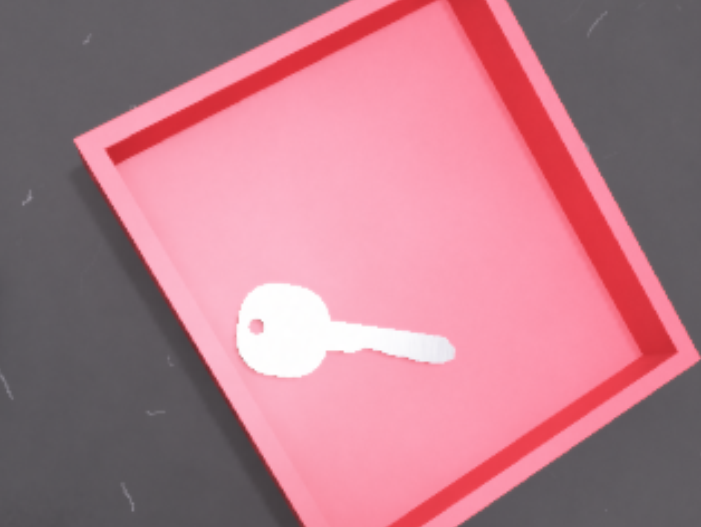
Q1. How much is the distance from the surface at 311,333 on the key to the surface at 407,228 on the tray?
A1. 3.7 centimetres.

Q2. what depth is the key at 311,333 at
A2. 17 centimetres.

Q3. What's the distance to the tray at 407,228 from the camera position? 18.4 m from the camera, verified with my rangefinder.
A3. About 18.4 centimetres, going by the photo. Is 18.4 m a typo?

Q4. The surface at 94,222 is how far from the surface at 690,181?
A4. 16.2 centimetres.

